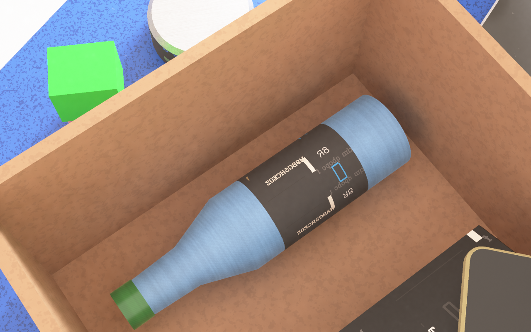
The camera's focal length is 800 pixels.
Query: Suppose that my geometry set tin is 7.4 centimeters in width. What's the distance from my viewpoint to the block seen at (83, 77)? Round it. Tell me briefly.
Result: 55 centimeters, roughly.
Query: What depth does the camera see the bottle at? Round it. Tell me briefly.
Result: About 54 centimeters from the camera.
